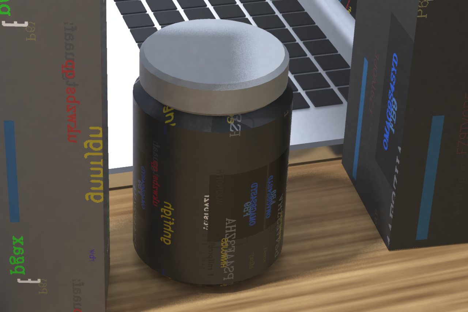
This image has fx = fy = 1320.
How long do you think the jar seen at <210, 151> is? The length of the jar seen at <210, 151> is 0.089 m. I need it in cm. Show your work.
True size = 8.9 cm (your figure)
Answer: 8.9 cm
